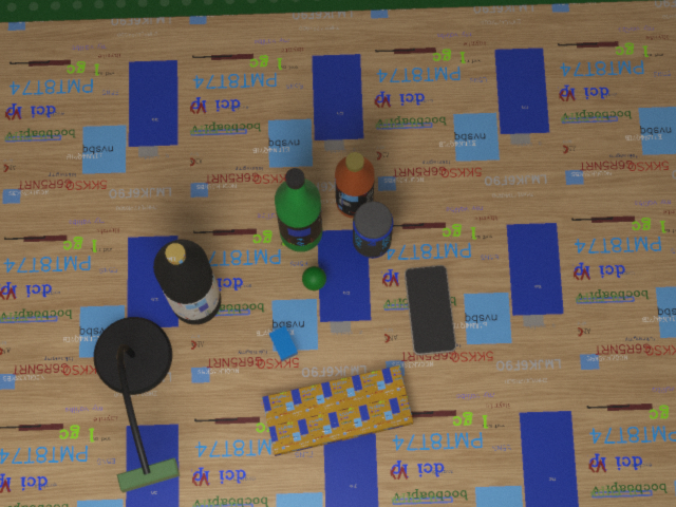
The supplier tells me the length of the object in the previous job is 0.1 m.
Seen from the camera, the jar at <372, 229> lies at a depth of 2.4 m.
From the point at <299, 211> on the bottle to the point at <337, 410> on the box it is 0.4 m.
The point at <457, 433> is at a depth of 2.4 m.
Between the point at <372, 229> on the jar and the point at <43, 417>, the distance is 0.6 m.
